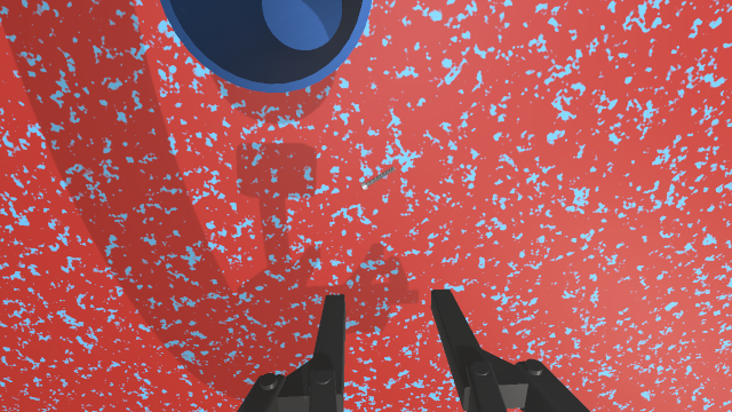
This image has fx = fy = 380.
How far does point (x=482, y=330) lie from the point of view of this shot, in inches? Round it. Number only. 11
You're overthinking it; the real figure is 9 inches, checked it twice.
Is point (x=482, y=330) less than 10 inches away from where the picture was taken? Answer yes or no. Yes
